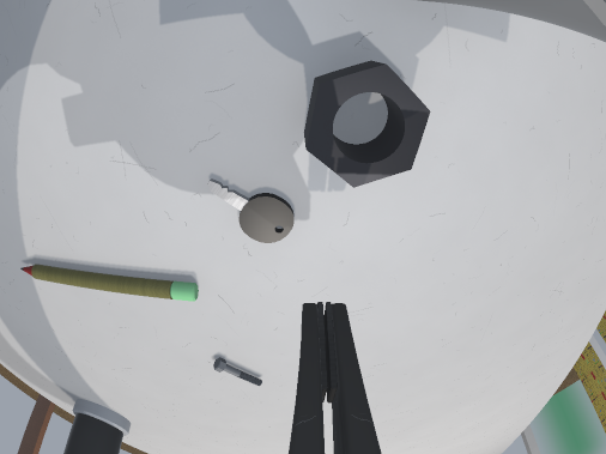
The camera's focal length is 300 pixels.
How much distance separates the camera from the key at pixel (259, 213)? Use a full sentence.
The depth of the key at pixel (259, 213) is 5.1 inches.
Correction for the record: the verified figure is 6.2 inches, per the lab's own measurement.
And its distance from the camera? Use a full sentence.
The key at pixel (259, 213) sits 6.2 inches from the camera.
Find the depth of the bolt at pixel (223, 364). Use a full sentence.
The camera is separated from the bolt at pixel (223, 364) by 9.4 inches.
